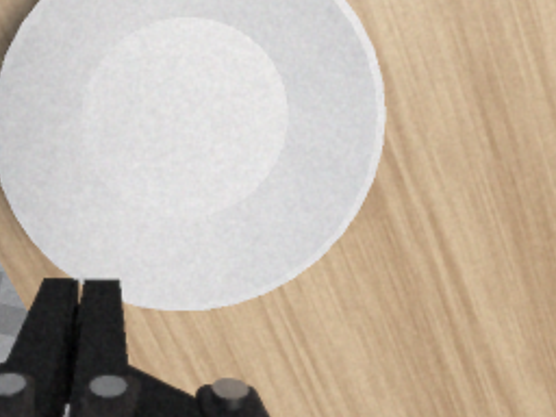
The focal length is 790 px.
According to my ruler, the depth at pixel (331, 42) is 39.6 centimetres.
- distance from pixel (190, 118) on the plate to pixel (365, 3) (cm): 10.8
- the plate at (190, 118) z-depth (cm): 41.2
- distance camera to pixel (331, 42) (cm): 39.6
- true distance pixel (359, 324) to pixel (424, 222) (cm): 7.2
